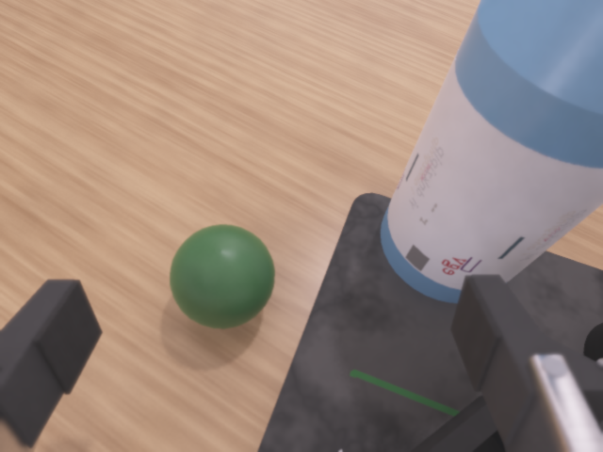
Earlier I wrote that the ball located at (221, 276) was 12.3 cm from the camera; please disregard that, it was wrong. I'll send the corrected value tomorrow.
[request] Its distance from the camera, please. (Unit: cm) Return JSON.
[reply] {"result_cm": 14.7}
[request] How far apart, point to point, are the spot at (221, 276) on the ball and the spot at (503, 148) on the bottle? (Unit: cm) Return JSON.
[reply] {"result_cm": 10.1}
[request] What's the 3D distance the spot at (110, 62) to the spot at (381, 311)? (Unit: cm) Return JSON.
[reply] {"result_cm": 23.3}
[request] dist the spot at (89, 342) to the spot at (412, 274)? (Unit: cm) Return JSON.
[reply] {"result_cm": 13.3}
